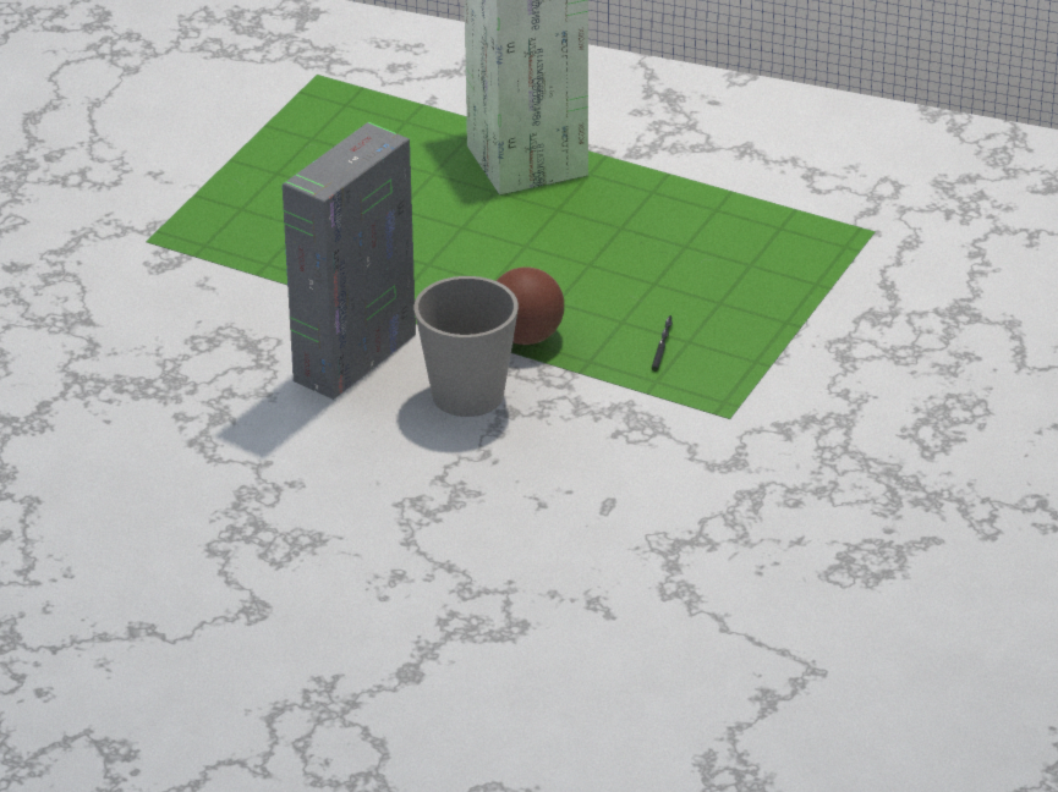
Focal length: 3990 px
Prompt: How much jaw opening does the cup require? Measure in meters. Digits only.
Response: 0.06

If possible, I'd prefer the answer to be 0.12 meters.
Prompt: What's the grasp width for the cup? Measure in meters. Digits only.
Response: 0.06

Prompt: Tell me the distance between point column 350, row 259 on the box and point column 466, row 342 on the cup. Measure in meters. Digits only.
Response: 0.1

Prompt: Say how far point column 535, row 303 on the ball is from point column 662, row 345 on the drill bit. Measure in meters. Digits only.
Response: 0.1

